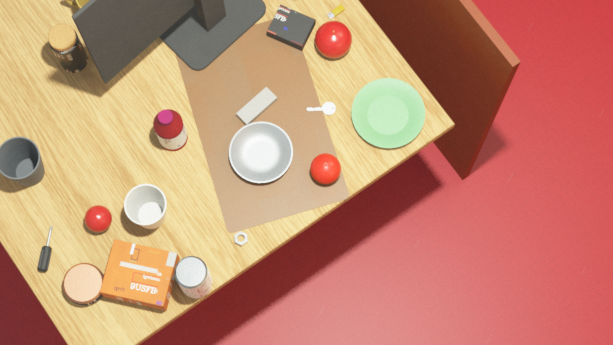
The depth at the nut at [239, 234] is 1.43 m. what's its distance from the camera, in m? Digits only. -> 1.43
